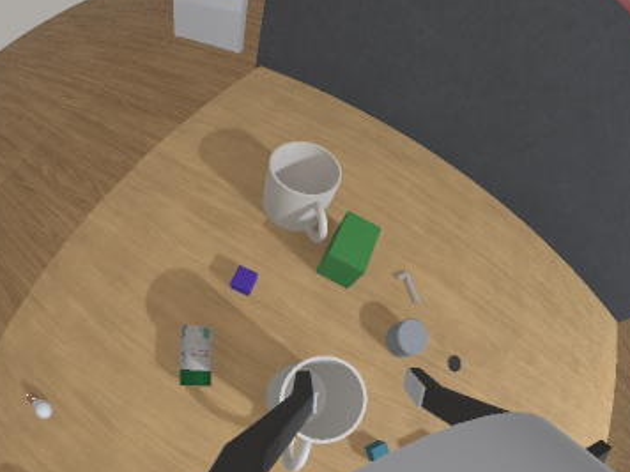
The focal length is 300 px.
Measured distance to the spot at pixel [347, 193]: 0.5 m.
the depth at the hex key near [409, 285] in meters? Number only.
0.439
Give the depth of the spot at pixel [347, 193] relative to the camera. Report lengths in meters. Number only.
0.5
